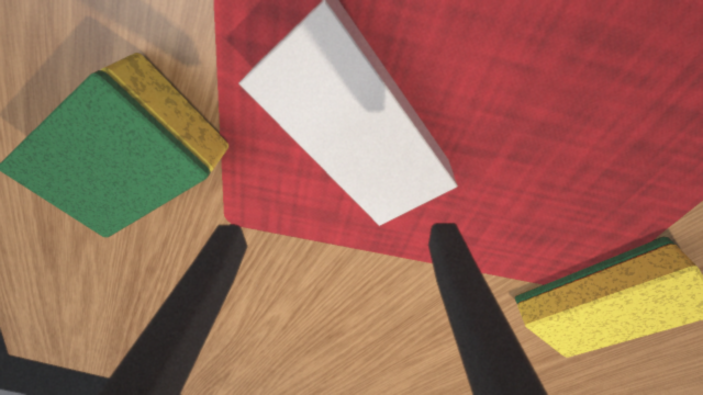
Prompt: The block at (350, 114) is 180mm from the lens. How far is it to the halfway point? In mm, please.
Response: 90mm.

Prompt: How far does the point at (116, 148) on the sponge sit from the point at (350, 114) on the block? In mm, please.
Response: 146mm.

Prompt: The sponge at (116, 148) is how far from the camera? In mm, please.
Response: 193mm.

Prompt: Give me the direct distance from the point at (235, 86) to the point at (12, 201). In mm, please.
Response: 262mm.

